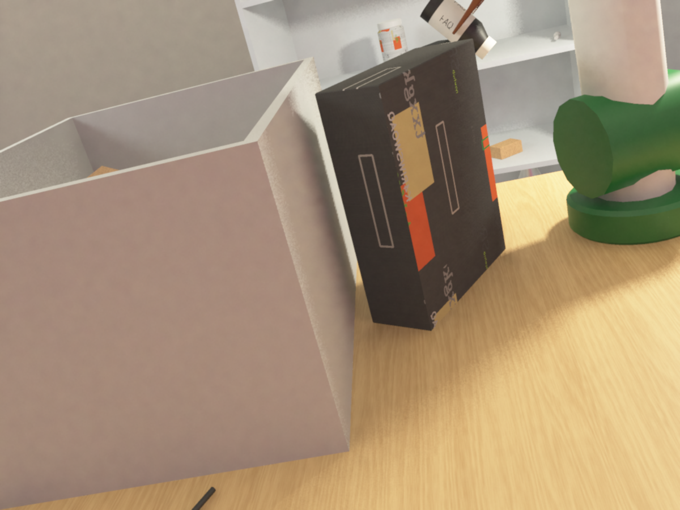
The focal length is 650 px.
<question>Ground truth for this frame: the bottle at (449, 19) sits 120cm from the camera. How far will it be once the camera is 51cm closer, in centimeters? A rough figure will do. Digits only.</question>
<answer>69</answer>
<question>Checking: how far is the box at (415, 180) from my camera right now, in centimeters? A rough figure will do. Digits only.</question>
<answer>71</answer>
